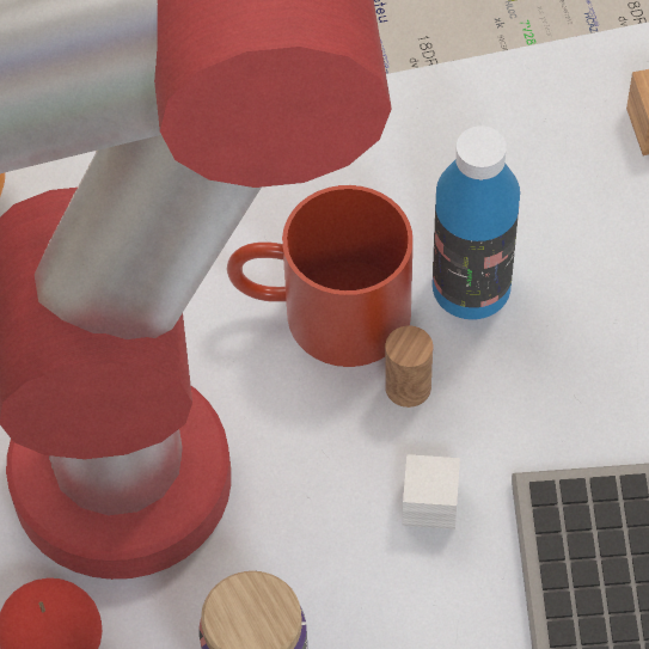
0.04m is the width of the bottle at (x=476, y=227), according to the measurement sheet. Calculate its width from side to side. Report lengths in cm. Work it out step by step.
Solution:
Physical span ~ 4.0 cm (given)
No estimate is needed, so the answer is 4.0 cm.
